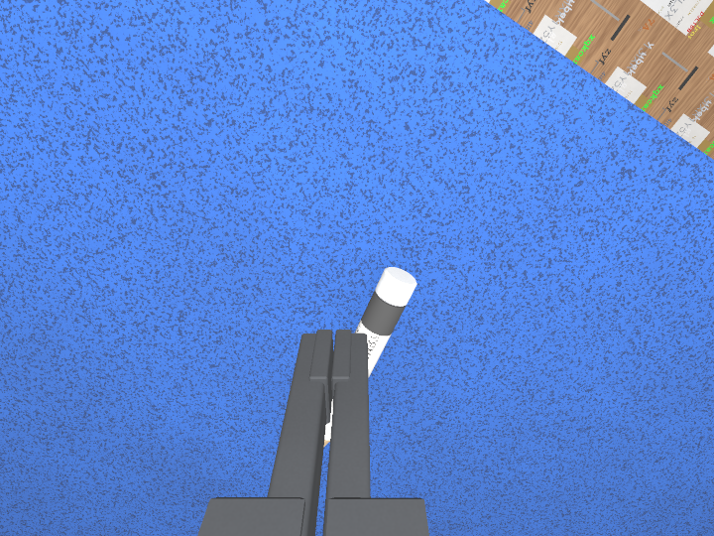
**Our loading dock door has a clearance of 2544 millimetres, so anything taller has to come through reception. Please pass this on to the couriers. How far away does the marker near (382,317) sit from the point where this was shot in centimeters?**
approx. 19 centimeters

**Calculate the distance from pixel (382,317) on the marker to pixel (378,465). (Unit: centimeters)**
approx. 11.8 centimeters

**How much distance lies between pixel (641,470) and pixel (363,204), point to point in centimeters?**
approx. 24.7 centimeters

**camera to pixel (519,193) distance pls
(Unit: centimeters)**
approx. 18.3 centimeters

